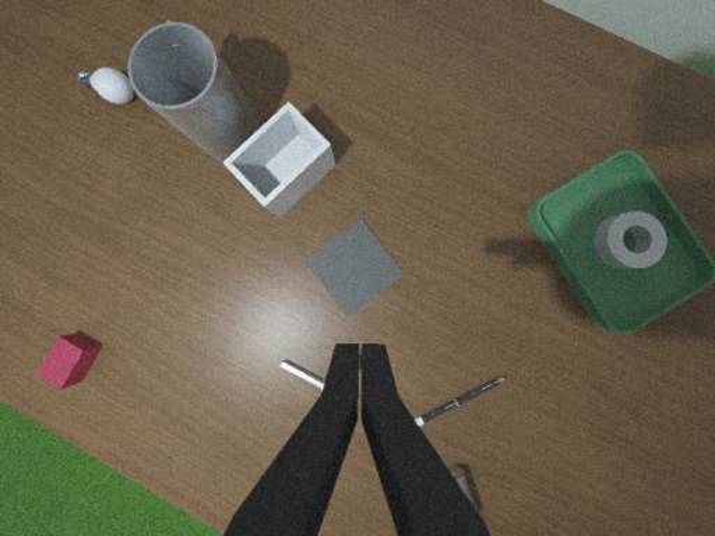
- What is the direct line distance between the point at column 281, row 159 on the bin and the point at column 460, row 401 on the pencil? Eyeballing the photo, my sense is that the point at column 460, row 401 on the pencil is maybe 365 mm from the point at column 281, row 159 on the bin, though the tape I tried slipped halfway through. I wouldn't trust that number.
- 361 mm.
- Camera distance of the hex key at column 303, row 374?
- 326 mm.
